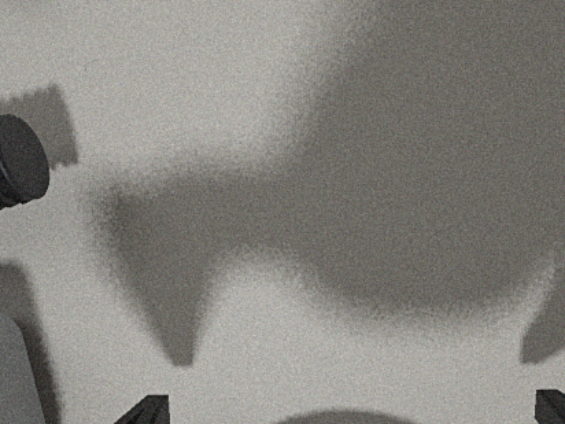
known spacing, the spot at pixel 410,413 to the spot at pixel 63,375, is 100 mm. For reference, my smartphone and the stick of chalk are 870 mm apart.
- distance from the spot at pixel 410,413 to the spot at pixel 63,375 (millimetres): 100
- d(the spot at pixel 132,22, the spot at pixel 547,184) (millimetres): 119
